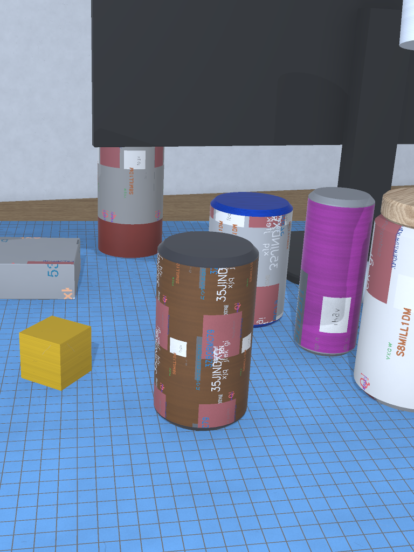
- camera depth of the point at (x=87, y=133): 3777 millimetres.
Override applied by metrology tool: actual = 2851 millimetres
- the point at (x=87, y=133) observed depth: 2851 millimetres.
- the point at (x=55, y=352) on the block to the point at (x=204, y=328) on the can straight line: 94 millimetres.
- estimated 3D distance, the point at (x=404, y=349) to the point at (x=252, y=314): 86 millimetres.
